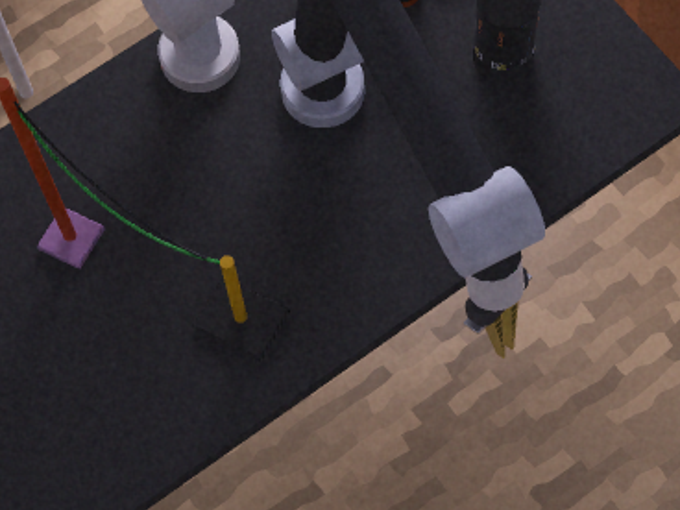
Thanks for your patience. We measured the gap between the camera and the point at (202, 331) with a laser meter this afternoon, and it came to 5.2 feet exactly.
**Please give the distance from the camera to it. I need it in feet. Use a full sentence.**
The point at (202, 331) is at a depth of 5.2 feet.

